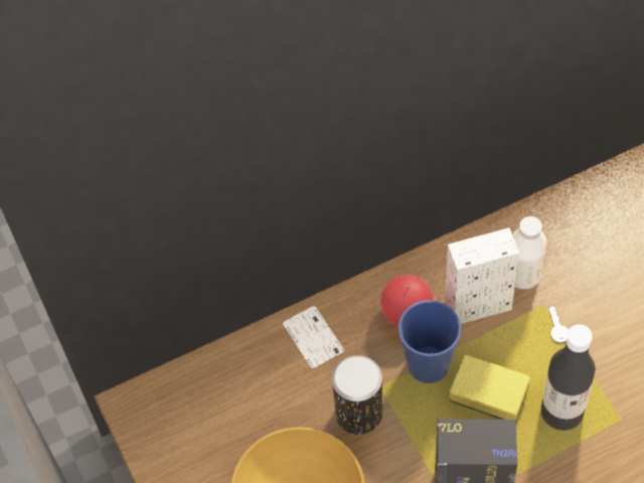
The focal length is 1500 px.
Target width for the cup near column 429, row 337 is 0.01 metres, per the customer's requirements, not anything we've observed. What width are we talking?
0.08 metres
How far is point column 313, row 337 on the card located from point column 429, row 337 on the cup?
0.17 metres
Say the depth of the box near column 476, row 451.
1.85 metres
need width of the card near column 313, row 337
0.05 metres
